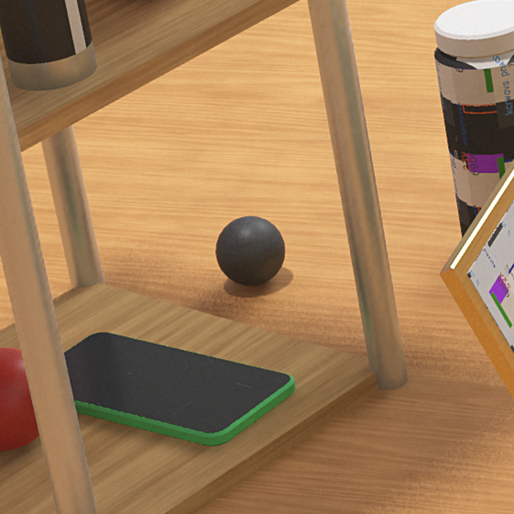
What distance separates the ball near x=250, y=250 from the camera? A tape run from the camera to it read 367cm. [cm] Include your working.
Depth = 367.0 cm (your figure)
Answer: 367.0 cm
